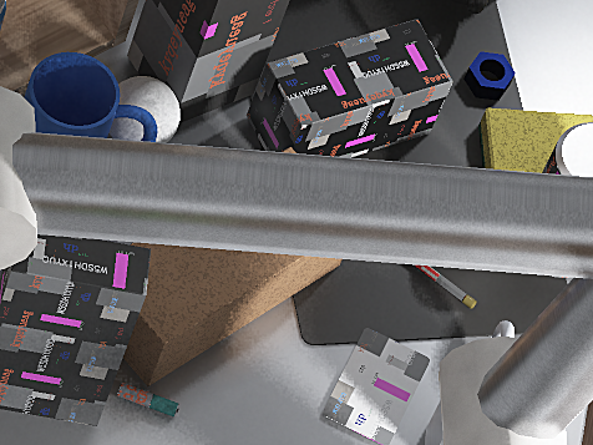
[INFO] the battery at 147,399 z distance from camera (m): 3.05
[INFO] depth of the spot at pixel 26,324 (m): 2.93
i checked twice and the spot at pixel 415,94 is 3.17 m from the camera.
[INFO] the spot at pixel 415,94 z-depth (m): 3.17
